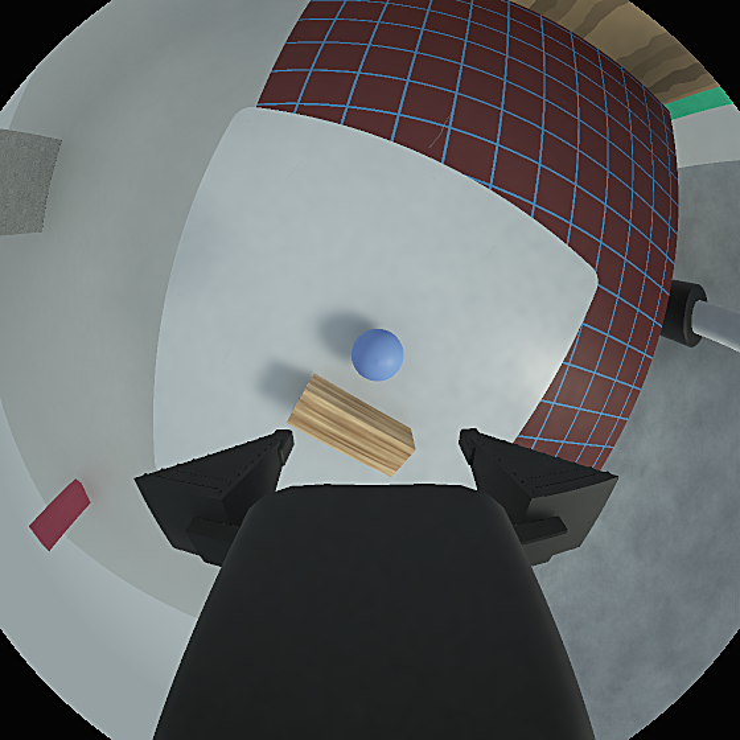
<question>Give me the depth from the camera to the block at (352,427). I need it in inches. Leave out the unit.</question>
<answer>8.6</answer>
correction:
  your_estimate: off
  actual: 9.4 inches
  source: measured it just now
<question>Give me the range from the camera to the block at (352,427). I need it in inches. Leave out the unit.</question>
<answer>9.4</answer>
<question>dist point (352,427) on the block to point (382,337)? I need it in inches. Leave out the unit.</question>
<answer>3.2</answer>
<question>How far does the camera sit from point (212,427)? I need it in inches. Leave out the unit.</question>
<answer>11.3</answer>
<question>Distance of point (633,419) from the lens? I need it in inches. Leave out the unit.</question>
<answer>15.5</answer>
